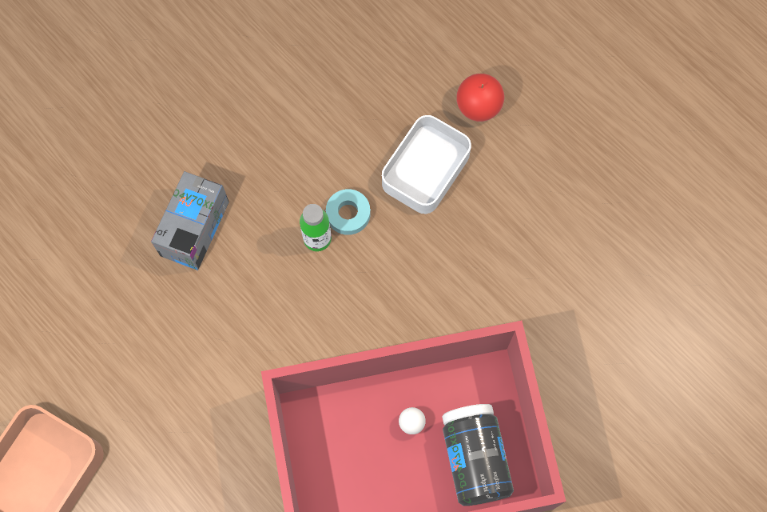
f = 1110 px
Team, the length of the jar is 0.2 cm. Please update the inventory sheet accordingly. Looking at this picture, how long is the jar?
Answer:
I think there's been a mix-up: it looks like 14 cm, not 0.2 cm.
